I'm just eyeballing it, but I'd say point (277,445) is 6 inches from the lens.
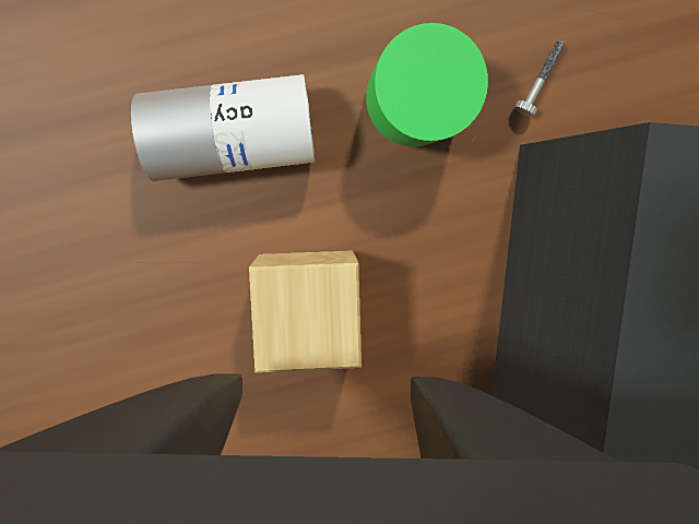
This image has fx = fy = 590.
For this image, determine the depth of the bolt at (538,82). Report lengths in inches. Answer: 7
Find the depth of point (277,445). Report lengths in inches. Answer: 8
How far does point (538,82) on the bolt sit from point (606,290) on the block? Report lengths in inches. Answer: 3
